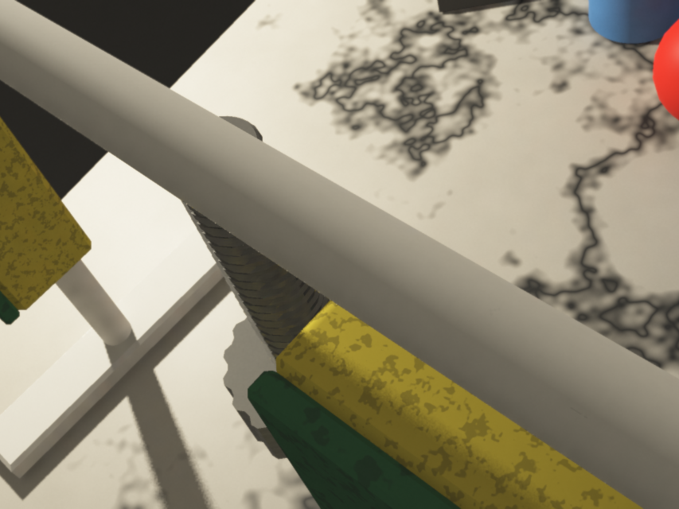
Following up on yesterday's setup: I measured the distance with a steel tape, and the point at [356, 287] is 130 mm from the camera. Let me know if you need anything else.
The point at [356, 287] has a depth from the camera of 130 mm.
